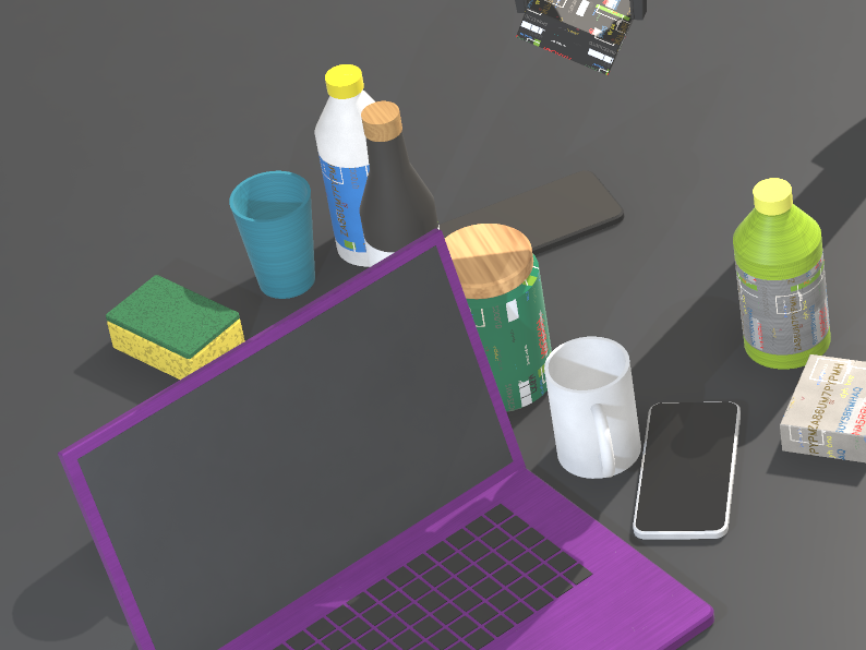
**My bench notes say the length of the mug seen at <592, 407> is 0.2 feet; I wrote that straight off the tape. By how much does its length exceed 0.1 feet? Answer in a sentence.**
That would be 0.1 feet.

